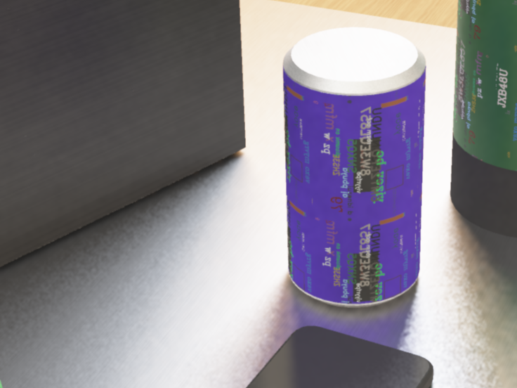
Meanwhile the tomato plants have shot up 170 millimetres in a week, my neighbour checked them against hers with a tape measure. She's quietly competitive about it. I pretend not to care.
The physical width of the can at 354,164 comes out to 64 millimetres.
